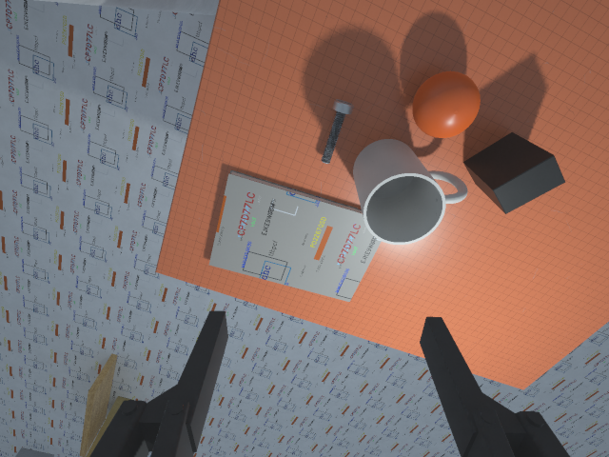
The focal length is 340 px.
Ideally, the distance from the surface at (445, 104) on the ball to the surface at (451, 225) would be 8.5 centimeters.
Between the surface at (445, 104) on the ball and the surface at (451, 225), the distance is 19.6 centimeters.
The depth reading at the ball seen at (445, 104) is 33.4 centimeters.
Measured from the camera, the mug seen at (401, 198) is 43.7 centimeters away.
